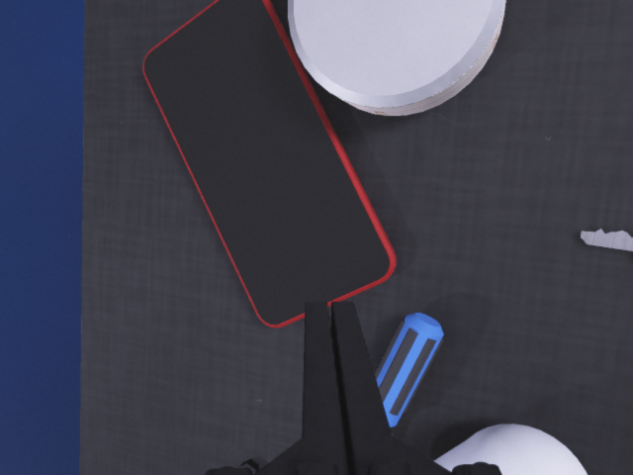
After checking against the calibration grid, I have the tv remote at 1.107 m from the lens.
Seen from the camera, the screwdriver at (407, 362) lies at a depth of 0.225 m.
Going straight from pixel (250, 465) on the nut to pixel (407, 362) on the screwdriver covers 0.11 m.
